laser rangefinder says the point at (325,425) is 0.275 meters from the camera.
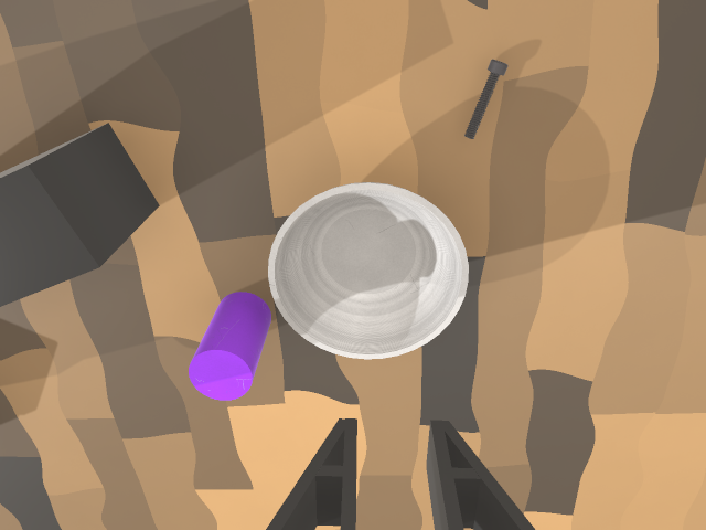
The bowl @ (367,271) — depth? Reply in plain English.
It's 0.229 meters away.
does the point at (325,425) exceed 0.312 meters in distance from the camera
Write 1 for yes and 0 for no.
0
